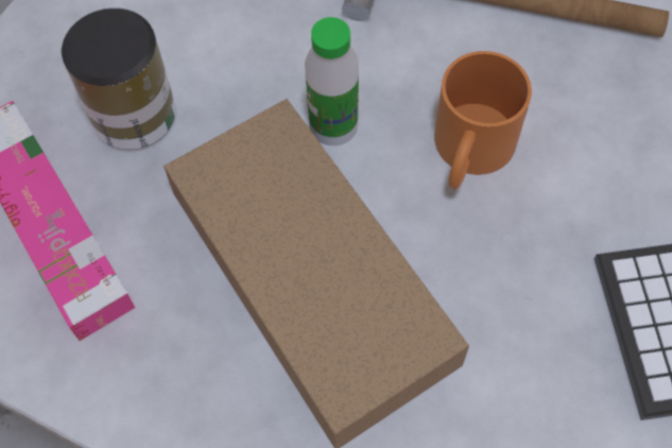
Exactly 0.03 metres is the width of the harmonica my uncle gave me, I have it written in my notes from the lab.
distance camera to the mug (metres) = 0.855
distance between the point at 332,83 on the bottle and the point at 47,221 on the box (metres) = 0.251
